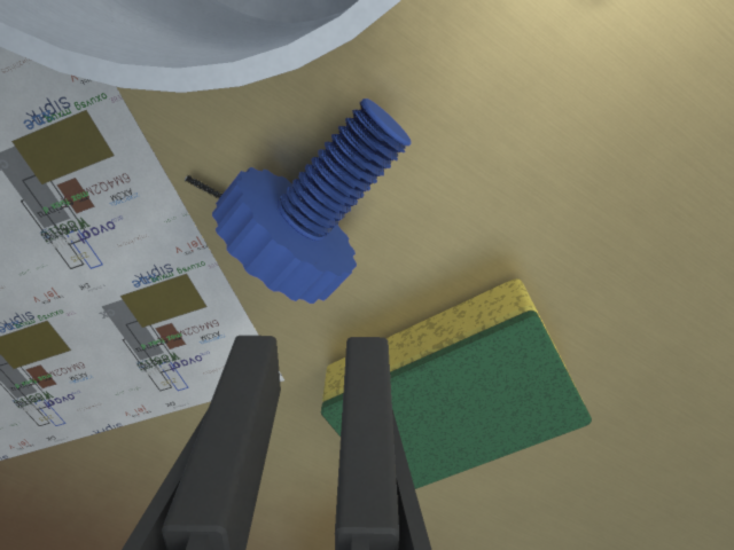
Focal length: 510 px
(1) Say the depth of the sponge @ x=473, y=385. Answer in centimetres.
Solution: 19 centimeters.
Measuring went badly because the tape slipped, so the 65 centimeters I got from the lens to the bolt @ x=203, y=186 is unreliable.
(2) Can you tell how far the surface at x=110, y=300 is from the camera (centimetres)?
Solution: Looks like 21 centimeters.
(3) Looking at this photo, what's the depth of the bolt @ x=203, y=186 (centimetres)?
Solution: That's 18 centimeters.
